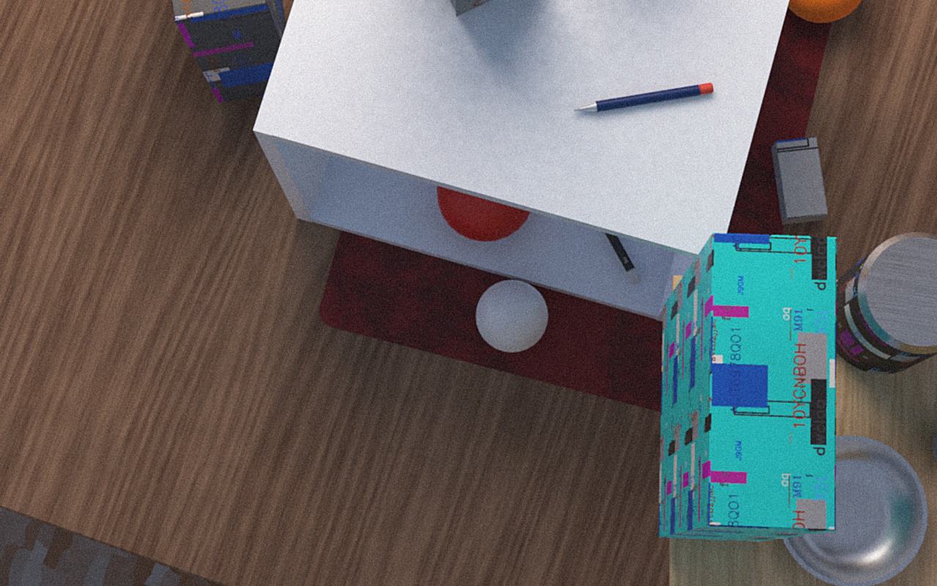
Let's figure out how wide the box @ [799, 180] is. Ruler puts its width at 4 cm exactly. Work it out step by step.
Real size: about 4.0 cm (given)
So the width is 4.0 cm.
